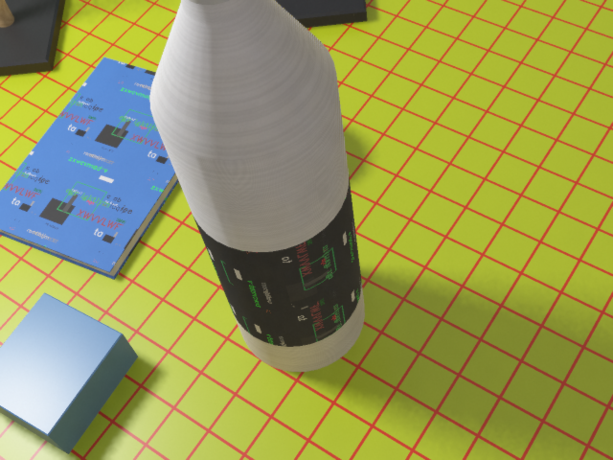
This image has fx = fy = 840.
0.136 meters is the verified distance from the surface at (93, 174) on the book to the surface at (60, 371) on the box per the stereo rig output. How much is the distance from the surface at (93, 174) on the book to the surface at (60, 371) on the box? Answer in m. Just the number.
0.136

